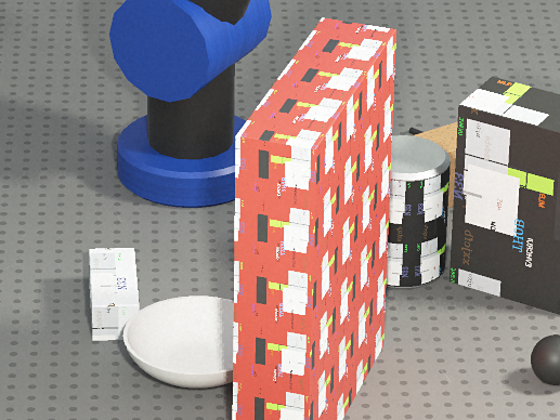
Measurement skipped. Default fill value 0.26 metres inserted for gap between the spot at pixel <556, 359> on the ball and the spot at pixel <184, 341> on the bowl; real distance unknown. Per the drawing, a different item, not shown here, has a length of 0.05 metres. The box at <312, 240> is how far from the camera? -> 2.12 metres
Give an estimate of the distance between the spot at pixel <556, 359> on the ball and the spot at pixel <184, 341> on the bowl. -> 0.3 metres
